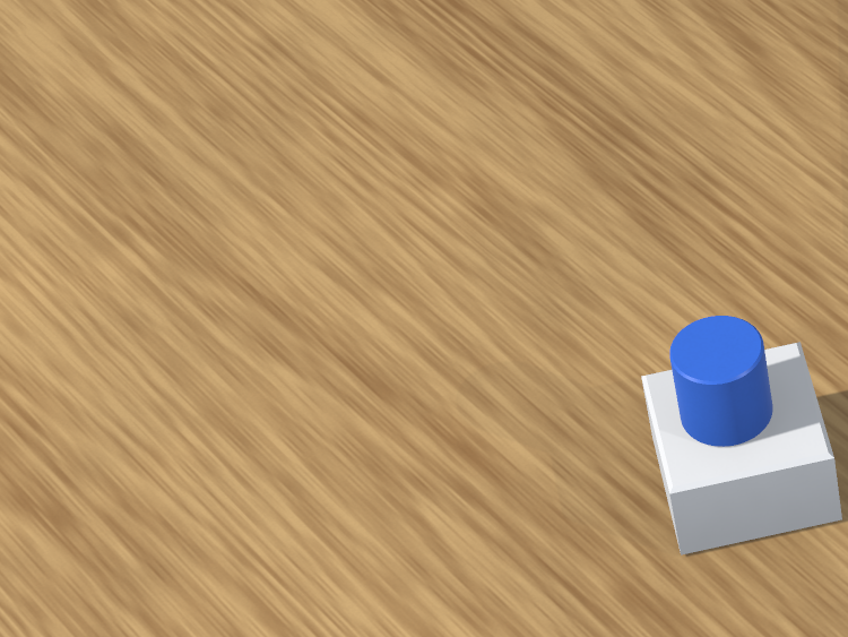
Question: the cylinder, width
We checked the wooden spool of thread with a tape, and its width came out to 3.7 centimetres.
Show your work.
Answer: Depth ~ 82.0 cm
Endpoints: (675, 388), (766, 373)
Size in the image = sqrt((766 - 675)**2 + (388 - 373)**2) = 92 px
Focal length ~ 3330 px
Real size = depth * size in the image / focal length = 82.0 * 92 / 3330 = 2.3 cm
